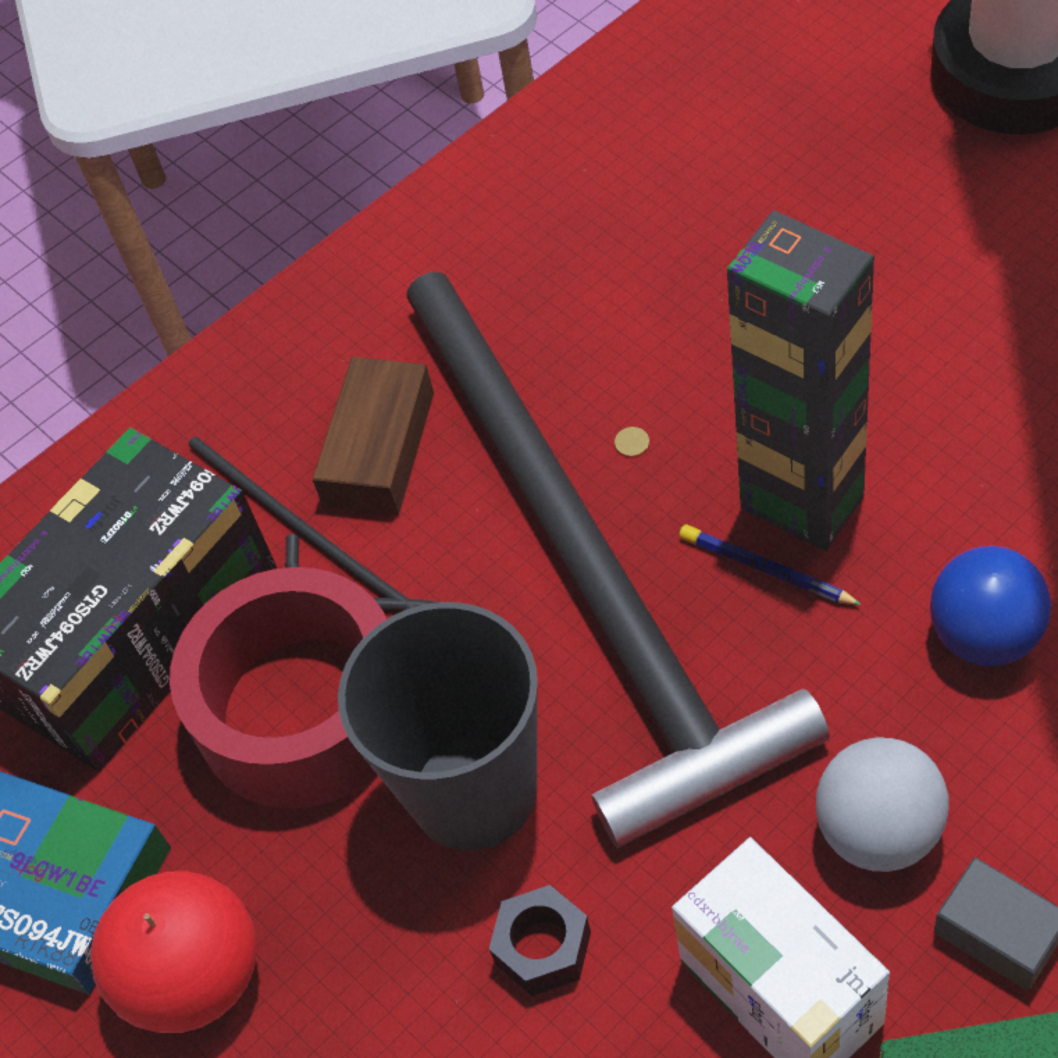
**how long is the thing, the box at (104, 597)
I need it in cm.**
14.5 centimetres

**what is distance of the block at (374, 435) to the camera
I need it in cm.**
97.9 centimetres

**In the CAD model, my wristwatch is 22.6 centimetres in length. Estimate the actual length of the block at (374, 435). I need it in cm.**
8.1 centimetres

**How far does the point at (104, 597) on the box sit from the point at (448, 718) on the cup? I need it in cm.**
16.3 centimetres

